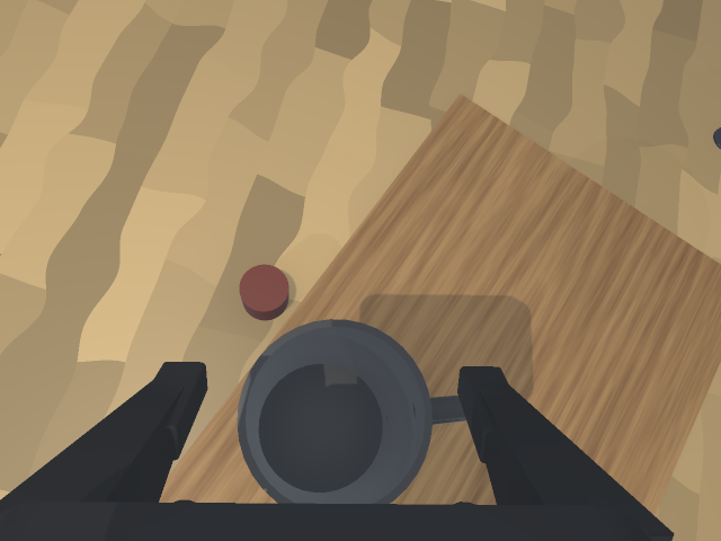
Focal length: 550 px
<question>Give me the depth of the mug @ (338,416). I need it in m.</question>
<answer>roughly 0.305m</answer>
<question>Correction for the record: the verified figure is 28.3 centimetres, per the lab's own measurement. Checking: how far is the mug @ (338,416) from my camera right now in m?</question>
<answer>0.283m</answer>
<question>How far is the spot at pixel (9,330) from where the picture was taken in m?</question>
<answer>roughly 0.281m</answer>
